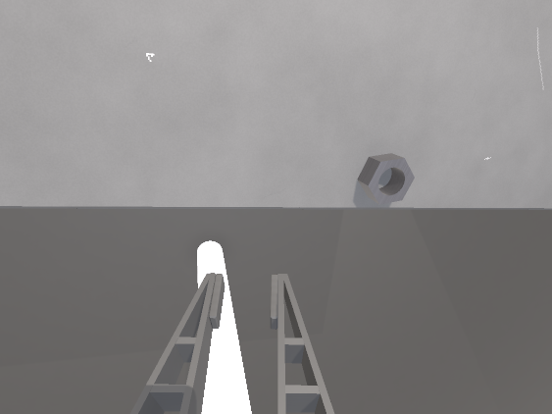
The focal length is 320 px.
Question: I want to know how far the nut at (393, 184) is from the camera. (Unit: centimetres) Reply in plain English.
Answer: Looks like 19.5 cm.

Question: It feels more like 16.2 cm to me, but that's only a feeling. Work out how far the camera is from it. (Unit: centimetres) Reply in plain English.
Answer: The camera is 19.5 cm from the nut at (393, 184).

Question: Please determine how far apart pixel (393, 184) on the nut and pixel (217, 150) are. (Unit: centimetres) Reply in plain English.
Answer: Somewhere around 10.6 cm.

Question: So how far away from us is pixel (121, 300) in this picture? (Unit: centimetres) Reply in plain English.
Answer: That's 114.9 cm.

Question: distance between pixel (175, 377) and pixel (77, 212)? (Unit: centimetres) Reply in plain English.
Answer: Around 108.5 cm.

